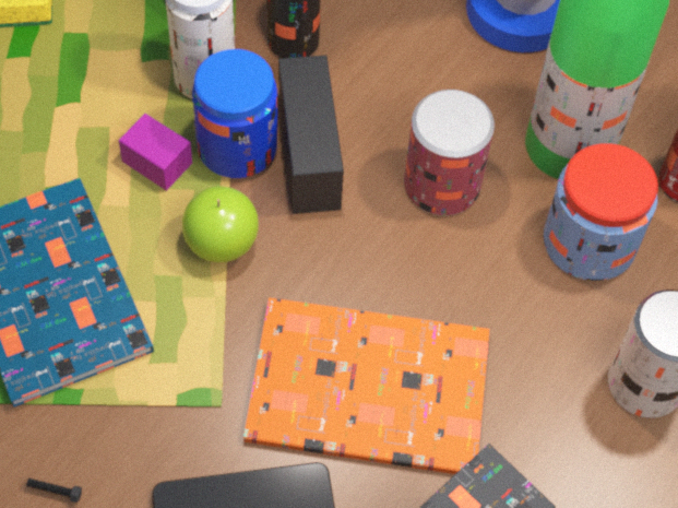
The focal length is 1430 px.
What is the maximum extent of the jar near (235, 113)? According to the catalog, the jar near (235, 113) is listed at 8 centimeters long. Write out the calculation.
Physical size = 8.0 cm (from the question)
So the length is 8.0 cm.
